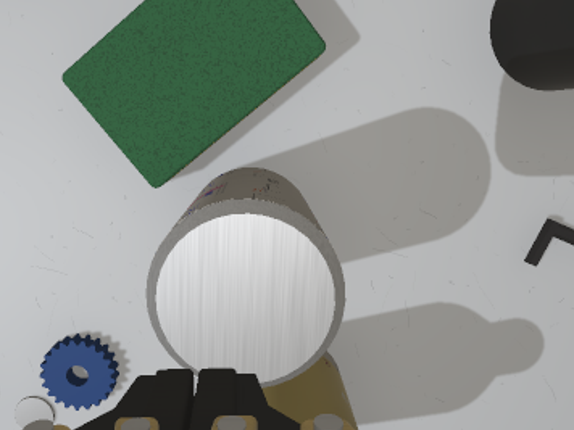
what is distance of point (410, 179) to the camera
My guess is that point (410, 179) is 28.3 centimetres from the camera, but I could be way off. Maybe 29 centimetres.
